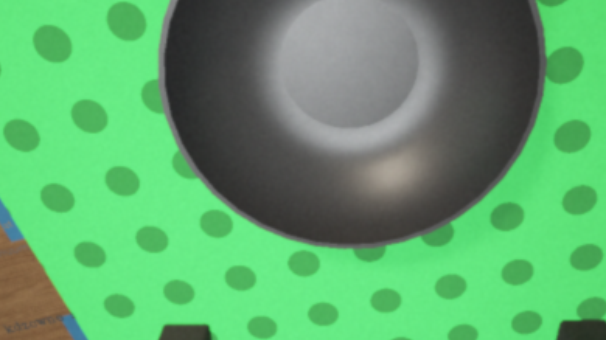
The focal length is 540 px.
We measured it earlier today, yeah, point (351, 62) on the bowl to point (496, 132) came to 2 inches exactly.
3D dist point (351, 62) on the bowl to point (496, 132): 2 inches
